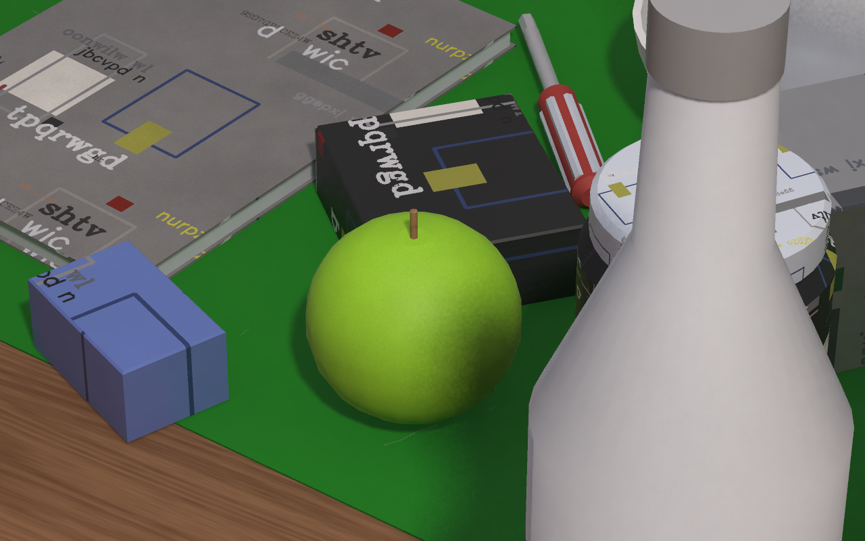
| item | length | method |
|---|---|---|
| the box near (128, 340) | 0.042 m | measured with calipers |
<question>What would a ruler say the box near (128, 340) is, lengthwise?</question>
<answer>0.042 m</answer>
